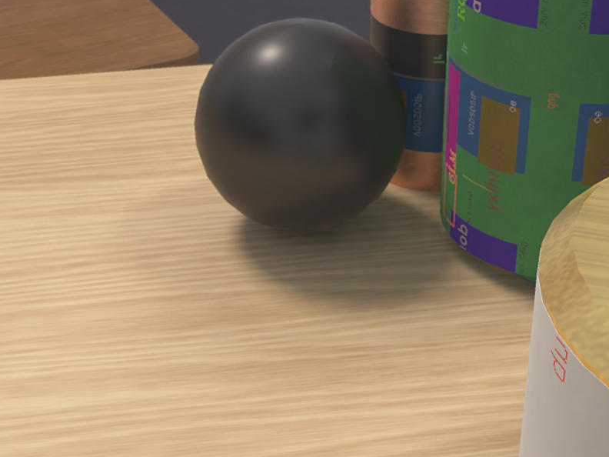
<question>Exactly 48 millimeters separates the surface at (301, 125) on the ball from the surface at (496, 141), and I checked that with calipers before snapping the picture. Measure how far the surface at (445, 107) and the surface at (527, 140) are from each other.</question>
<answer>I get 33 millimeters.</answer>
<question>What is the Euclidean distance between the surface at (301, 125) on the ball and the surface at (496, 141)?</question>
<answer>I get 48 millimeters.</answer>
